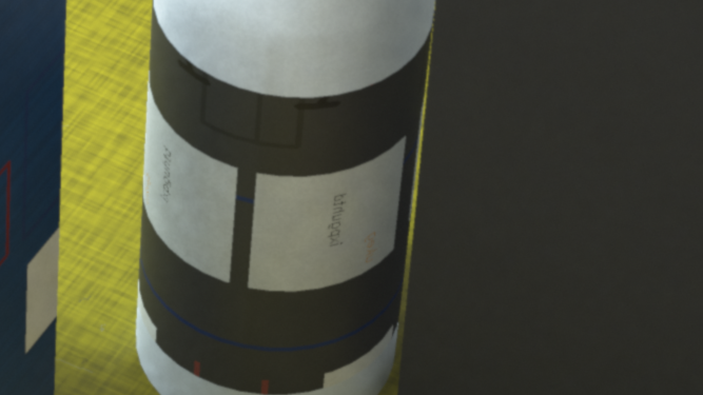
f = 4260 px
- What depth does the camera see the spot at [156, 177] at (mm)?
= 957
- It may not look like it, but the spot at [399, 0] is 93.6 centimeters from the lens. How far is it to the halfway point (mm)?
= 468
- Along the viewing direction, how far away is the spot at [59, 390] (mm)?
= 1029
